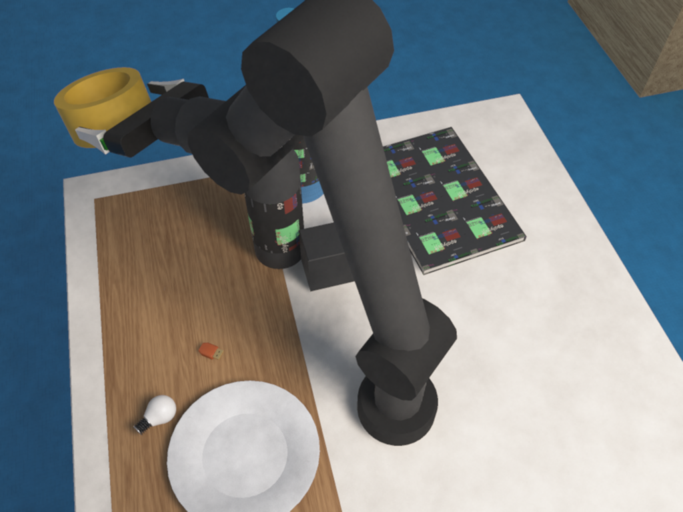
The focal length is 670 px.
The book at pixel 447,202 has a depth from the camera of 104.3 centimetres.
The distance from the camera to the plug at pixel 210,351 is 89.8 centimetres.
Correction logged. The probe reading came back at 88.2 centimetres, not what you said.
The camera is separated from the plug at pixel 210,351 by 88.2 centimetres.
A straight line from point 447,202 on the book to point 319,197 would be 19.6 centimetres long.
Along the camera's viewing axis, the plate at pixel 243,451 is 81.2 centimetres out.
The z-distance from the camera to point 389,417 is 80.2 centimetres.
